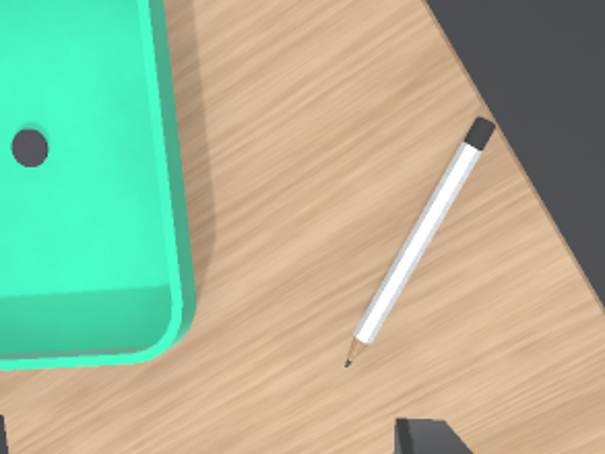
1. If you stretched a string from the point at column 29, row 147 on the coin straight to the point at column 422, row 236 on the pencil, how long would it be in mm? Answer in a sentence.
In the real scene, the point at column 29, row 147 on the coin and the point at column 422, row 236 on the pencil are separated by 210 mm, point to point.
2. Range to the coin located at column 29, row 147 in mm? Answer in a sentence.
The coin located at column 29, row 147 sits 429 mm from the camera.
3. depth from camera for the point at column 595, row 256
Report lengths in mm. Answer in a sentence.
The camera sees the point at column 595, row 256 at a depth of 1190 mm.
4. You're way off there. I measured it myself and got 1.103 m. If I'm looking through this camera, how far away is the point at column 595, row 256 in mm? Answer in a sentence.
The camera sees the point at column 595, row 256 at a depth of 1103 mm.
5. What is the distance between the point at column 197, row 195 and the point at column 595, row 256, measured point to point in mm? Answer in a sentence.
In the real scene, the point at column 197, row 195 and the point at column 595, row 256 are separated by 850 mm, point to point.
